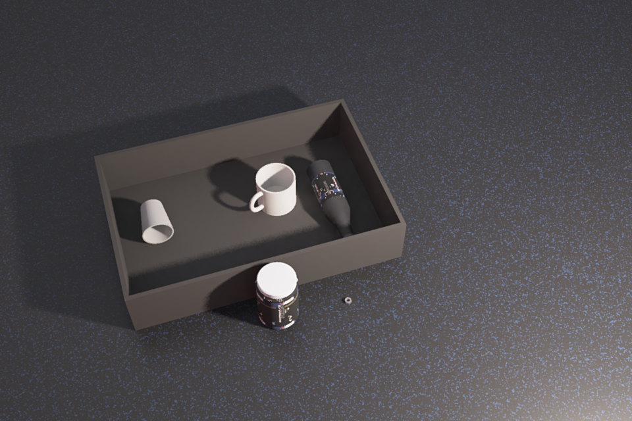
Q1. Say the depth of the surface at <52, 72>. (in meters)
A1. approximately 2.1 meters

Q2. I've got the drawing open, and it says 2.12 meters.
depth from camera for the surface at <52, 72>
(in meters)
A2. 2.12 meters

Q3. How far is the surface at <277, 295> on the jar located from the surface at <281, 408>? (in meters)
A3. approximately 0.22 meters

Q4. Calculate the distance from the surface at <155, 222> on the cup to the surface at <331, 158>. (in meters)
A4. approximately 0.48 meters

